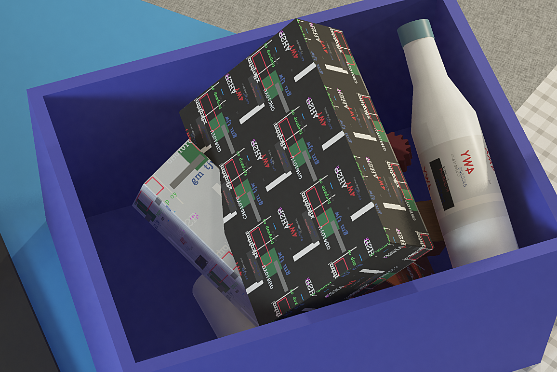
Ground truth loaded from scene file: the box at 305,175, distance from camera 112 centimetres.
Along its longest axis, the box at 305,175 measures 17 centimetres.
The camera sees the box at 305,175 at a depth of 112 centimetres.
